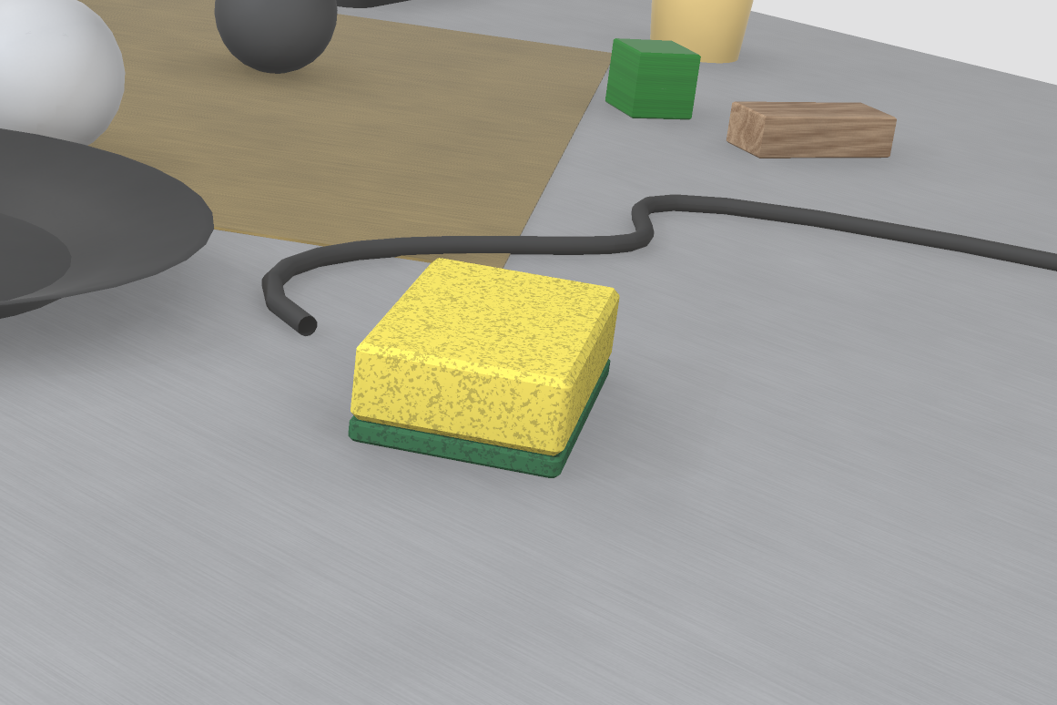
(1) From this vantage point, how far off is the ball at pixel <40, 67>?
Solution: It's roughly 72.5 centimeters from the lens.
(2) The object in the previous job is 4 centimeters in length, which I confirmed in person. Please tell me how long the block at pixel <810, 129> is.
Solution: 7.7 centimeters end to end.
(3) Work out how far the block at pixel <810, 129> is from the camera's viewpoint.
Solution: 90.6 centimeters from the camera.
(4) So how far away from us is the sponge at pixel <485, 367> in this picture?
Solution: I'd estimate 52.6 centimeters.
